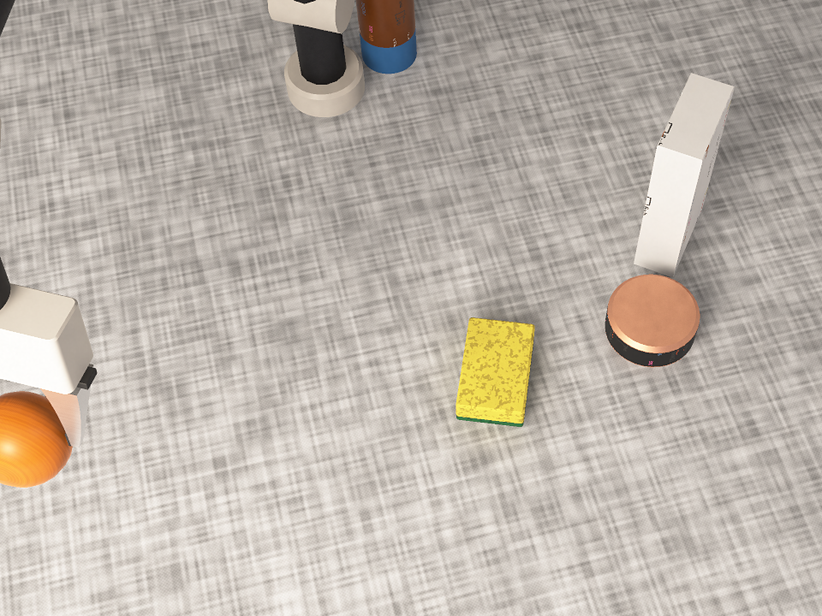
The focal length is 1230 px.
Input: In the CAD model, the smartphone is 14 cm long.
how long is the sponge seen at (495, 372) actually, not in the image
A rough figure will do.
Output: 10 cm
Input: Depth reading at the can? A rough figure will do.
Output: 113 cm
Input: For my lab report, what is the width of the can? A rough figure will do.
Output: 8 cm
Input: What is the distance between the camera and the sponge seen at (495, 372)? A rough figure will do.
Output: 111 cm
